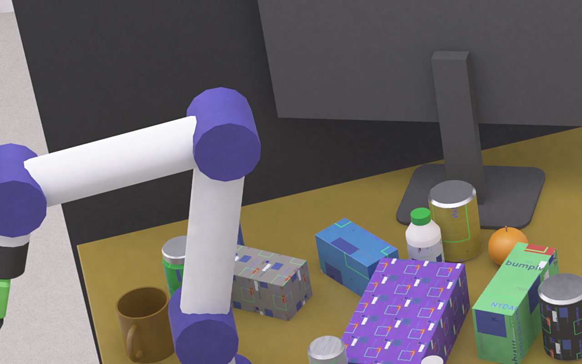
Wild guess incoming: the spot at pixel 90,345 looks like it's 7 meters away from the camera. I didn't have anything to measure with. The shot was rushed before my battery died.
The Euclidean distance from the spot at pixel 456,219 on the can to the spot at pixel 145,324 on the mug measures 0.5 meters.
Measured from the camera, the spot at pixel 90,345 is 5.04 meters away.
